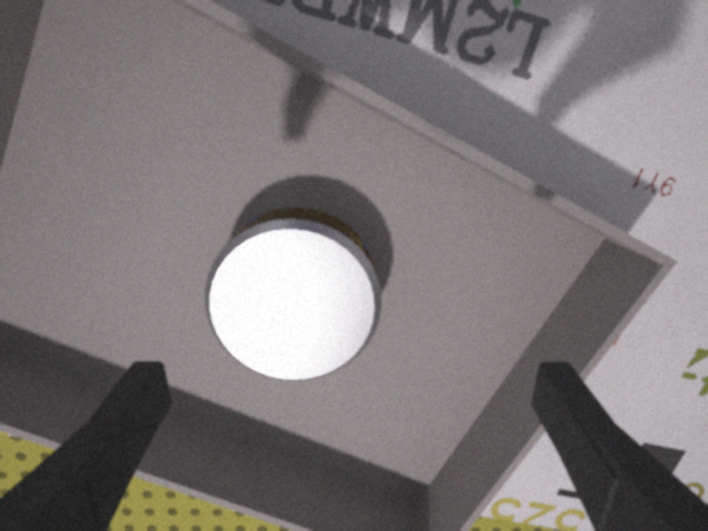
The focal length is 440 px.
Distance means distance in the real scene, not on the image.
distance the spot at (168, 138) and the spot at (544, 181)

19.2cm

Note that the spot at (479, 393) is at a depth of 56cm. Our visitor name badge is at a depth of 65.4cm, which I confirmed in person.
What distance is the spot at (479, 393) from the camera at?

56cm

